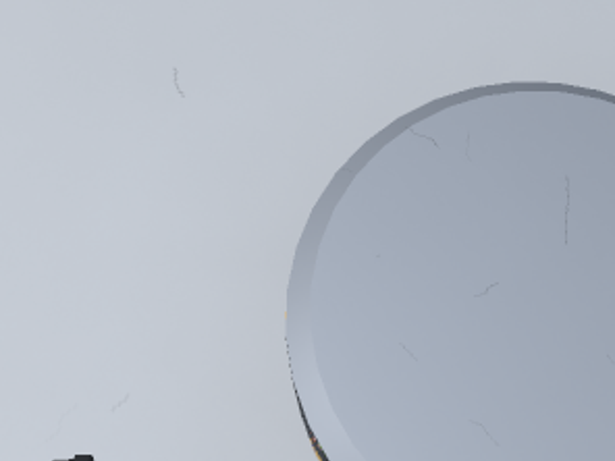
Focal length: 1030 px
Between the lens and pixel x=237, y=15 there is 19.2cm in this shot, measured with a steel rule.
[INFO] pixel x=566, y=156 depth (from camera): 14.7cm
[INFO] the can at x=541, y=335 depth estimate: 13.7cm
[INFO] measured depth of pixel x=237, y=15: 19.2cm
